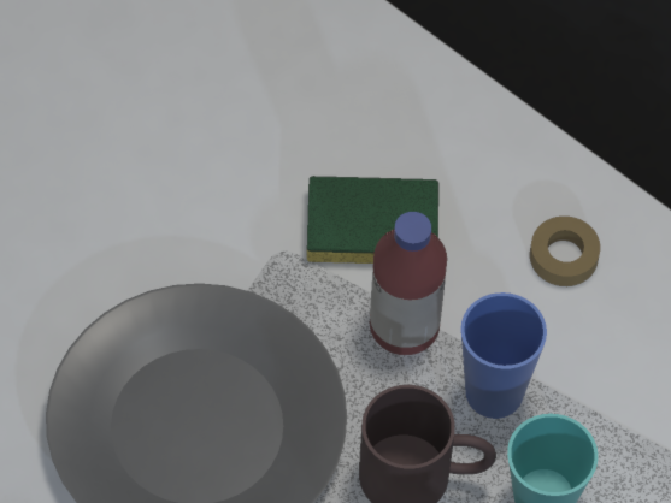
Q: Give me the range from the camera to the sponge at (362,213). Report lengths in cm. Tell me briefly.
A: That's 254 cm.
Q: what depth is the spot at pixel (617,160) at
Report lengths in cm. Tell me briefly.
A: That's 293 cm.
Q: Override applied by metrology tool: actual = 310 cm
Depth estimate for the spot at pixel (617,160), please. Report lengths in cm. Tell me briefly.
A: Based on your figure, 310 cm.
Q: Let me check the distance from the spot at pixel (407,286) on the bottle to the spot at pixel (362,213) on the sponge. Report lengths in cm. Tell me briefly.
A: 17 cm
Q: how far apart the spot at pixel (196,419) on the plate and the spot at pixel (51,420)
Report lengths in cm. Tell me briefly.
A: Straight line: 13 cm.
